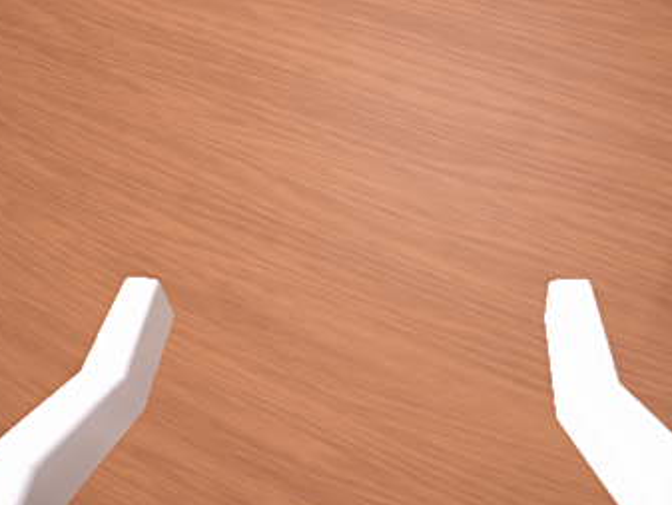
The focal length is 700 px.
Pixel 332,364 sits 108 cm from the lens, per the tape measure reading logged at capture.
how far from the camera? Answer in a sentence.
The camera is 108 cm from pixel 332,364.

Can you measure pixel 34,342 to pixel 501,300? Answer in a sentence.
It comes to 88.1 cm.

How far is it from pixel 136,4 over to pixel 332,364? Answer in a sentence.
It comes to 69.2 cm.

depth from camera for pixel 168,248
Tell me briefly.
115.5 cm.

